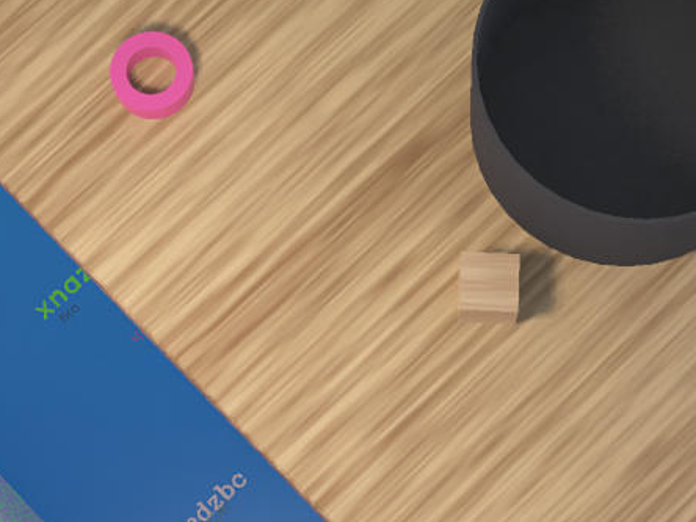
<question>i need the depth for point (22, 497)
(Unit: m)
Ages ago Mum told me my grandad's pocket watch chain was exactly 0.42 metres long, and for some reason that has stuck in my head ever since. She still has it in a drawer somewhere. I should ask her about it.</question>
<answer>2.26</answer>
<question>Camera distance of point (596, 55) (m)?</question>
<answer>1.43</answer>
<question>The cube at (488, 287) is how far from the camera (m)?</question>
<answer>1.37</answer>
